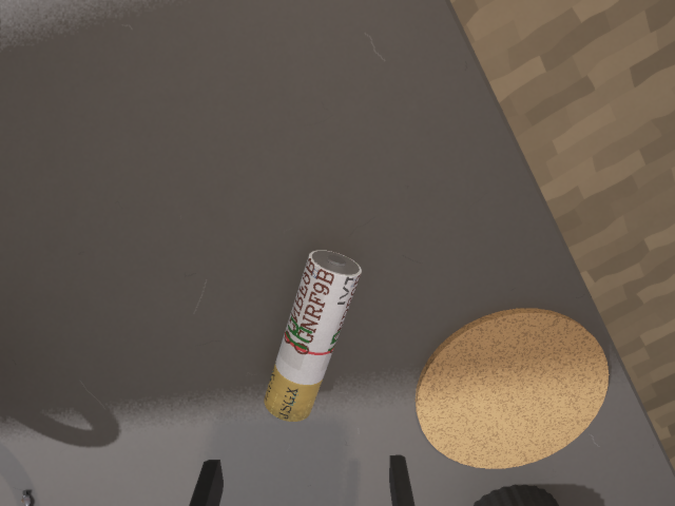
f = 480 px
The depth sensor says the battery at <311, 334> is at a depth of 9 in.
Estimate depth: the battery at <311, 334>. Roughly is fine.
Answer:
9 in
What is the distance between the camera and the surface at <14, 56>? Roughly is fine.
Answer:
8 in
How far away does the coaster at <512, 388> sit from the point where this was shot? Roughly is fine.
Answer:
11 in
